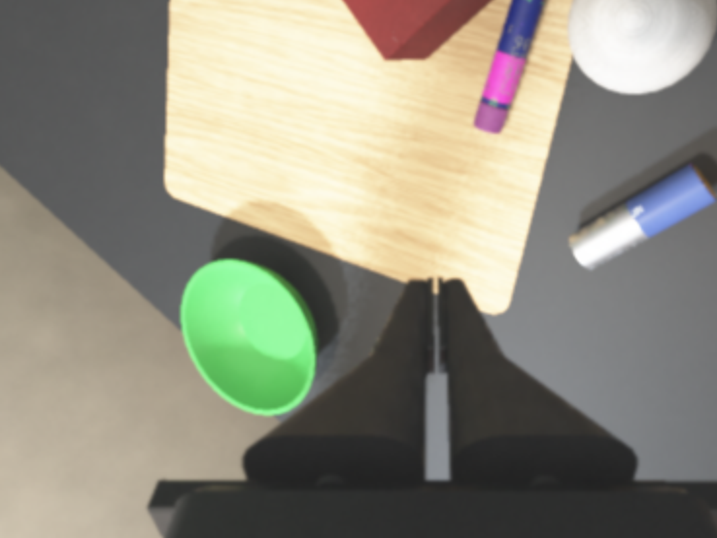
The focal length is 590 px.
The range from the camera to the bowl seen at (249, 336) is 461 millimeters.
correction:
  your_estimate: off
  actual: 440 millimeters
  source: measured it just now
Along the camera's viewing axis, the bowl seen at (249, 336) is 440 millimeters out.
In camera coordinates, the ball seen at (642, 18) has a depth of 204 millimeters.
